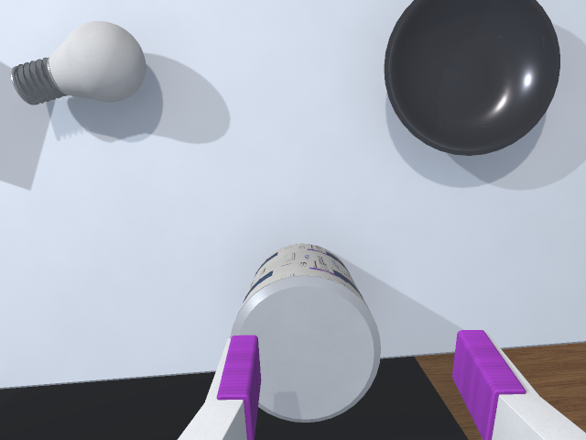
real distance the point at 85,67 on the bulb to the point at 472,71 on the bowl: 25 cm
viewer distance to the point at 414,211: 30.7 cm
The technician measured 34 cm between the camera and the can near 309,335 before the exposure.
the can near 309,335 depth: 34 cm
